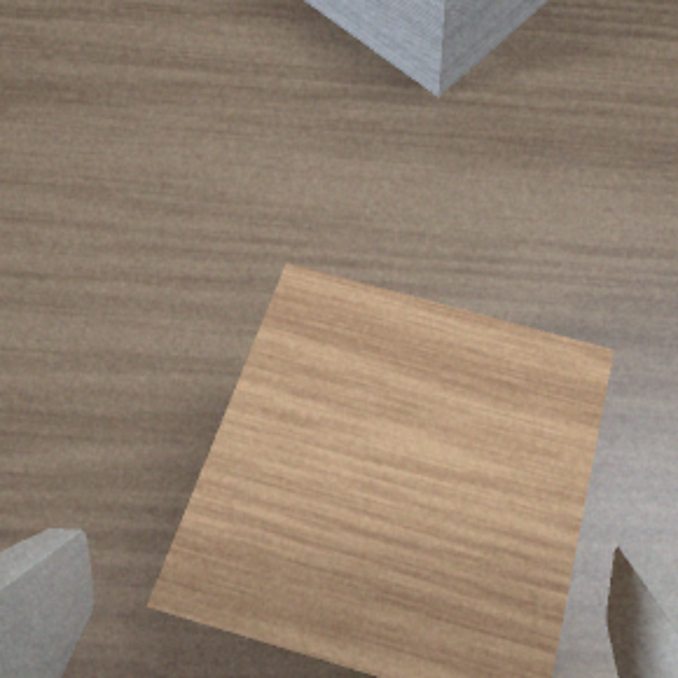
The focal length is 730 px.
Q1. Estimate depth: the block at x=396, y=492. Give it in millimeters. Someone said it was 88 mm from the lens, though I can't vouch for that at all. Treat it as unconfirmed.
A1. The camera sees the block at x=396, y=492 at a depth of 94 mm.

